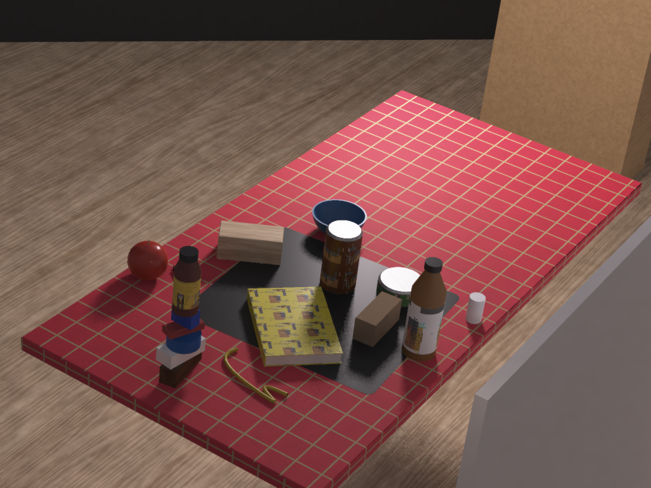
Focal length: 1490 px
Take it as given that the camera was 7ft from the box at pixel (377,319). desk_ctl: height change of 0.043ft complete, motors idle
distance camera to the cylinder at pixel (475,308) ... 7ft
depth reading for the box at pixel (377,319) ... 7ft
